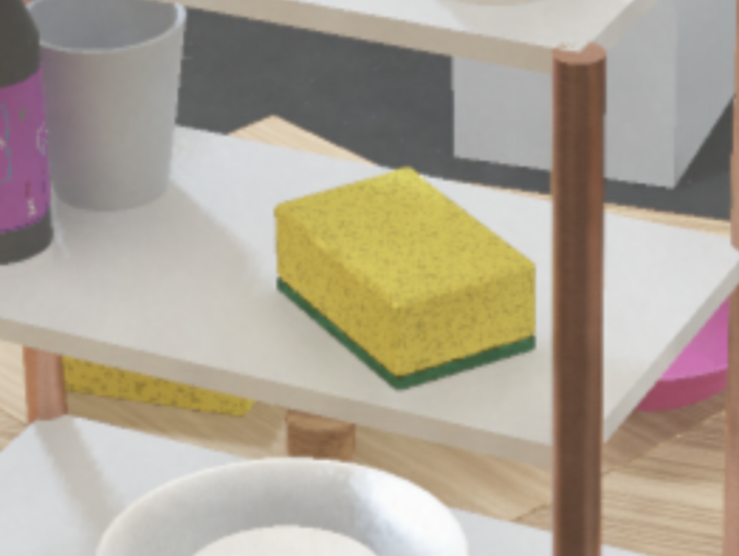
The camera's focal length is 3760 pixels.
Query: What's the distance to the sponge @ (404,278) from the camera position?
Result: ~1.44 m
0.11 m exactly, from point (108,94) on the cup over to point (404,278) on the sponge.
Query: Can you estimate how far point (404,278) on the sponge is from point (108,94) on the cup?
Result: 0.11 m
